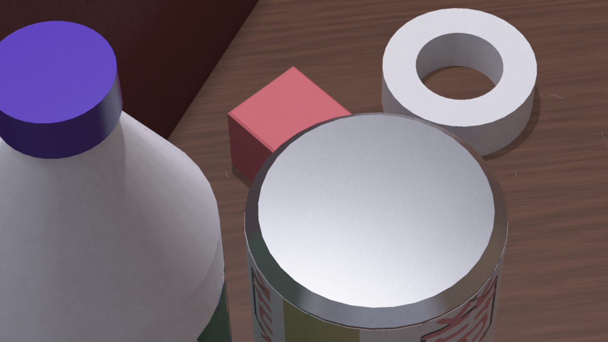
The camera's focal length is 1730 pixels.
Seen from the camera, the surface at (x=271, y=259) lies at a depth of 475 millimetres.
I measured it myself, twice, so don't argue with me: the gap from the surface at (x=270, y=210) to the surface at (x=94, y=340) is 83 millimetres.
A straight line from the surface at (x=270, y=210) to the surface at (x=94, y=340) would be 83 millimetres long.
